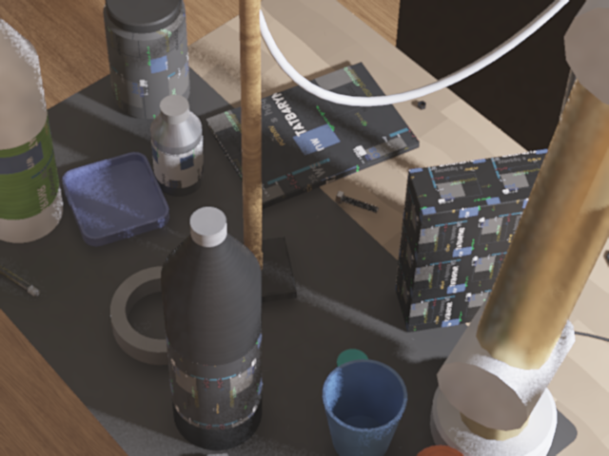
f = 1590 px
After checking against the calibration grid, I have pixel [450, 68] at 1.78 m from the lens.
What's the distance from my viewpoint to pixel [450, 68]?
1.78 m
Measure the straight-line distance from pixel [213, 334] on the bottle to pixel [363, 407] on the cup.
0.2 m
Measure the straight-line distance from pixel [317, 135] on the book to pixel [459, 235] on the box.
0.26 m
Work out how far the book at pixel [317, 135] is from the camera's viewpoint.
1.46 m
